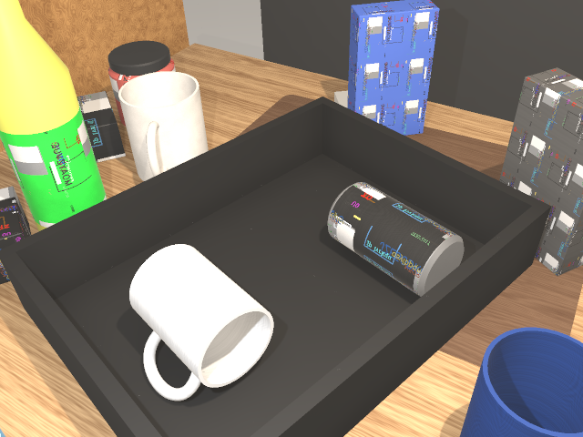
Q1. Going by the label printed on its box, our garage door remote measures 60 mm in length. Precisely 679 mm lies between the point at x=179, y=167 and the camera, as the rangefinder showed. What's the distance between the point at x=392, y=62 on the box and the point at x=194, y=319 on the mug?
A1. It comes to 483 mm.

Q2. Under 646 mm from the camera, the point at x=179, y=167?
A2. No

